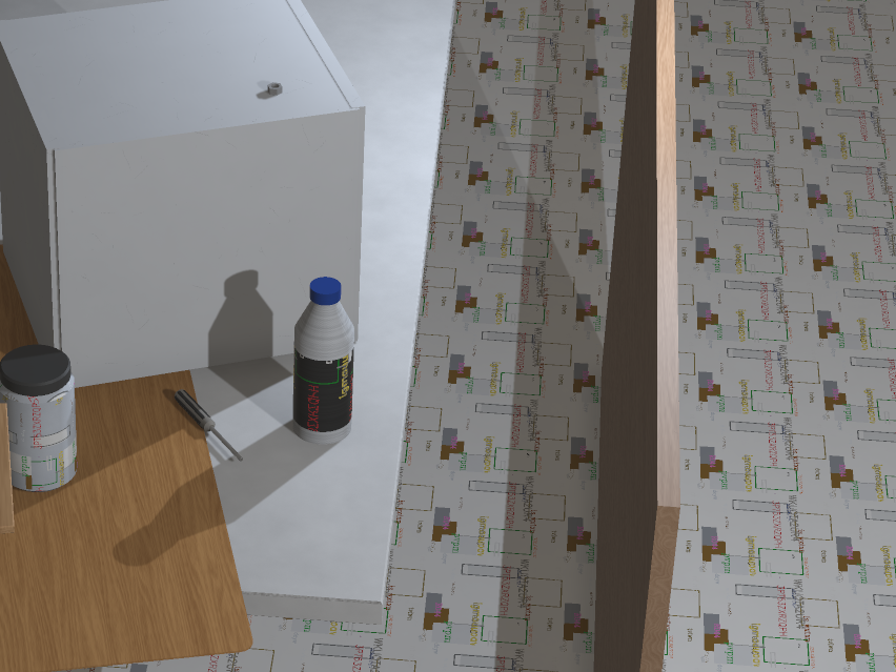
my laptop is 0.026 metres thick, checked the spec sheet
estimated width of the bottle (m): 0.06
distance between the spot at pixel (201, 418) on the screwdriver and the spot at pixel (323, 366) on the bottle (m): 0.14
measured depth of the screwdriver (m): 2.86
